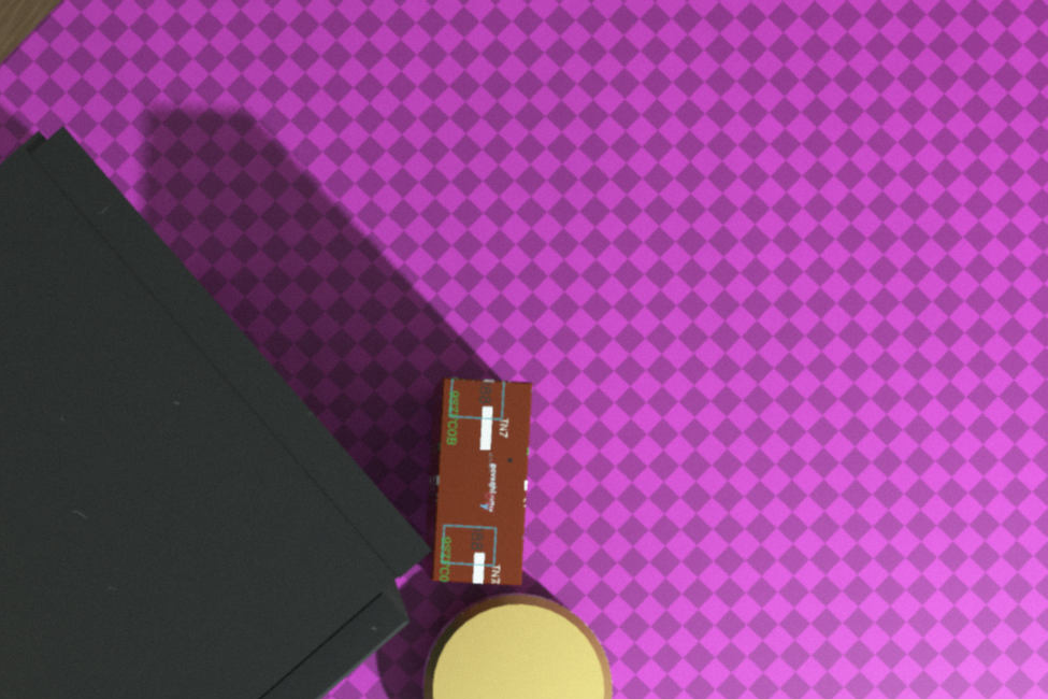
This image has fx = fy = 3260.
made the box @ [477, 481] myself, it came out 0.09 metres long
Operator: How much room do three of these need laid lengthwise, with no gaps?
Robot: 0.27 metres
